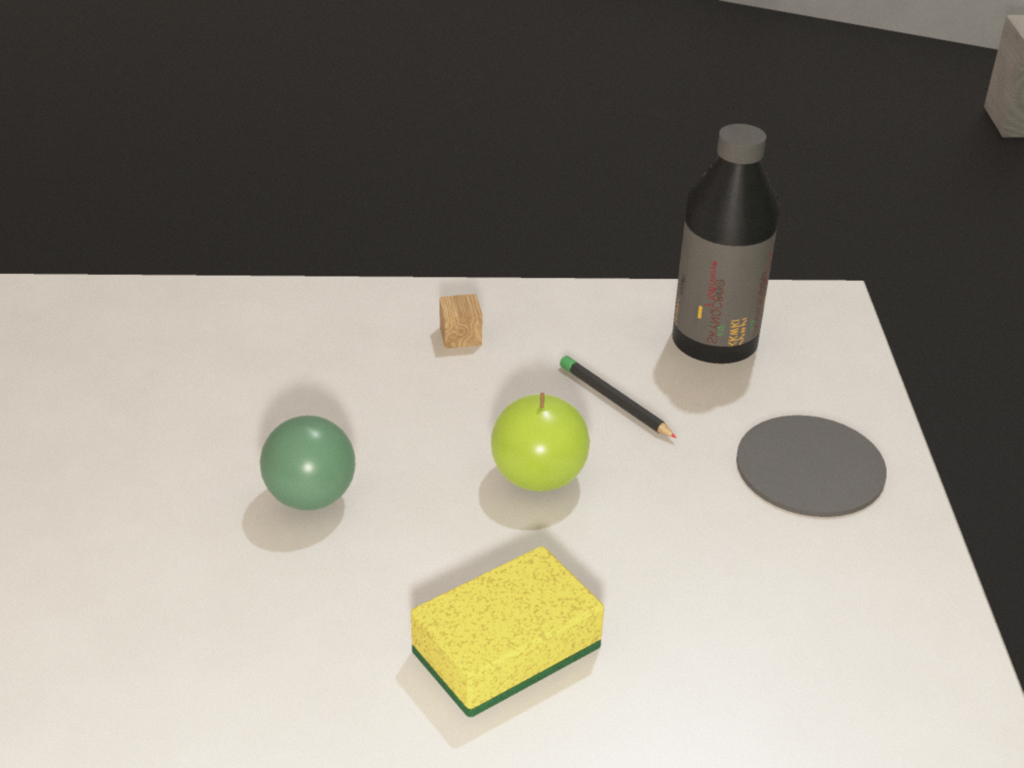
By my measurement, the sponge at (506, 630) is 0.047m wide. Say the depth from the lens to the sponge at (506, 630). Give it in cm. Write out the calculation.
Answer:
Physical span ≈ 4.7 cm, as given
Edge pixels: (479, 576), (536, 681)
Span in pixels = √((536 − 479)² + (681 − 576)²) = 119 px
Focal length ≈ 1420 px
Depth = focal length × physical span / span in pixels = 1420 × 4.7 / 119 = 56.1 cm
